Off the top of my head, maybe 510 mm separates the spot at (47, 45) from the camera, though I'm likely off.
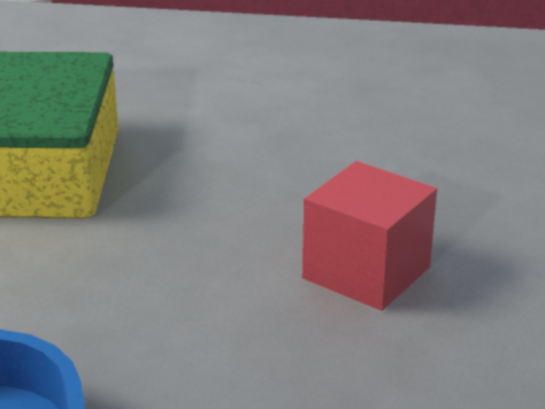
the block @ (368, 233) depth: 389 mm
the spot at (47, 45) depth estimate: 589 mm
